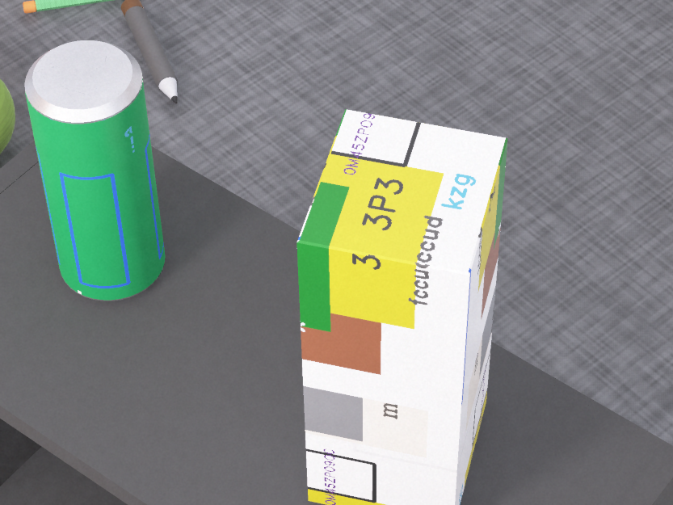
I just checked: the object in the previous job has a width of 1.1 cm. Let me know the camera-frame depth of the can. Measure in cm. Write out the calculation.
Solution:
Real size ≈ 5.2 cm
Opposite edges: (42, 177), (153, 163)
Size in pixels = √((153 − 42)² + (177 − 163)²) = 112 px
Focal length ≈ 1870 px
Depth = focal length × real size / size in pixels = 1870 × 5.2 / 112 = 86.8 cm
